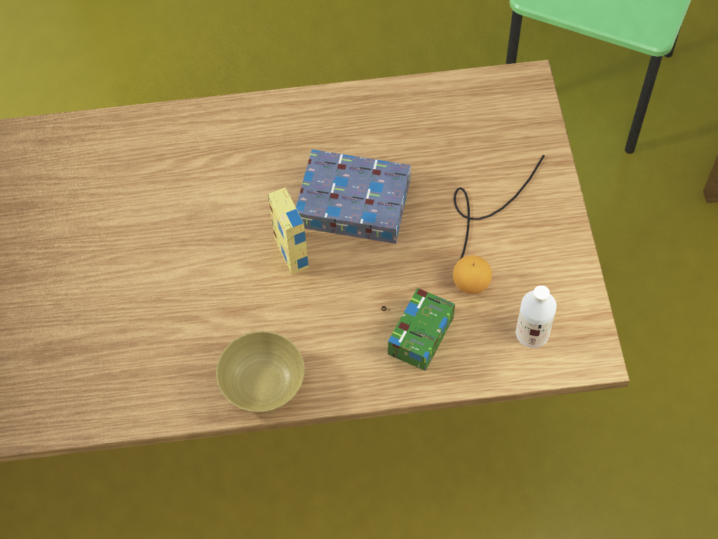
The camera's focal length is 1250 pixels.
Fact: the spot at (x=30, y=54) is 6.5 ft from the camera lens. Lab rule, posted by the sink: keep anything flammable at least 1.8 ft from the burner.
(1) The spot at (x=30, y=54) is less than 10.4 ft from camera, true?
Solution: yes
